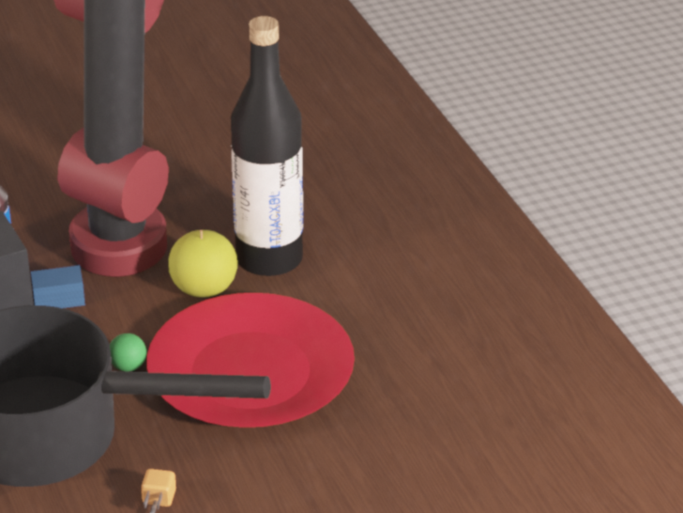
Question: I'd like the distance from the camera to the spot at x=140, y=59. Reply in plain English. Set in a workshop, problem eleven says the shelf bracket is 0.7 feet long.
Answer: Relative to the camera, the spot at x=140, y=59 sits at a depth of 6.8 feet.

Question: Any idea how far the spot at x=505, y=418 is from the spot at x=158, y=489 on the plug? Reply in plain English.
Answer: Straight-line distance, the spot at x=158, y=489 on the plug to the spot at x=505, y=418: 1.2 feet.

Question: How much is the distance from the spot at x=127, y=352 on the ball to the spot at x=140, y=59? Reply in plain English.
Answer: From the spot at x=127, y=352 on the ball to the spot at x=140, y=59 it is 1 foot.

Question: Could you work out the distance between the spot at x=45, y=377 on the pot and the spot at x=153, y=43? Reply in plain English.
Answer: In the real scene, the spot at x=45, y=377 on the pot and the spot at x=153, y=43 are separated by 2.2 feet, point to point.

